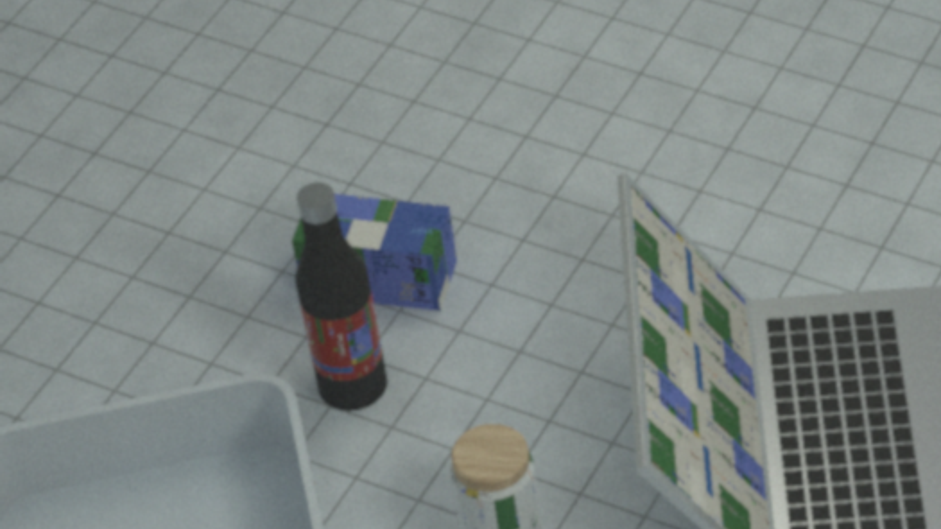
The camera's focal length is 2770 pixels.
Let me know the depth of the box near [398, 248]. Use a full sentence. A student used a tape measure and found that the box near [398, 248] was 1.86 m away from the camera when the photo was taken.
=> The distance from the camera to the box near [398, 248] is 1.86 m.
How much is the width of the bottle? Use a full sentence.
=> The span of the bottle from edge to edge is 0.05 m.
